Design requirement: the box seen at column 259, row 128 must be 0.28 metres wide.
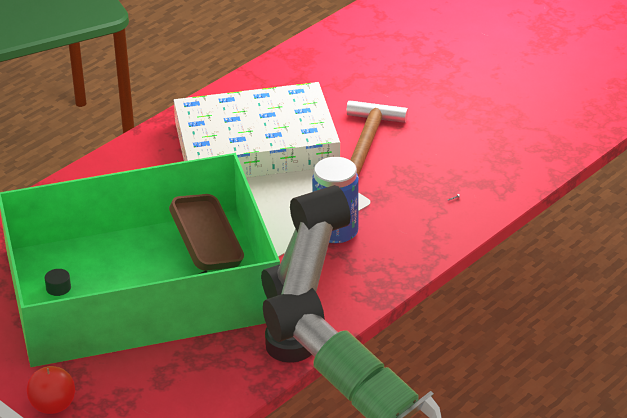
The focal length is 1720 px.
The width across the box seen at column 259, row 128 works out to 0.27 metres.
